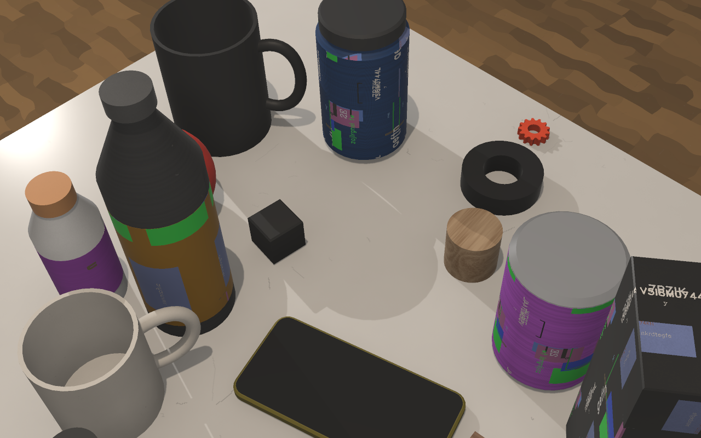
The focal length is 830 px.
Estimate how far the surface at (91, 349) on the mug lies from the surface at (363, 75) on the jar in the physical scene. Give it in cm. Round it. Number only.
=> 28
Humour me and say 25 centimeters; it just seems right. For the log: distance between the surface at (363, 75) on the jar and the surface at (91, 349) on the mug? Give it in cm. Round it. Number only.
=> 28
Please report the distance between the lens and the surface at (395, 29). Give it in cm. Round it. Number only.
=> 62
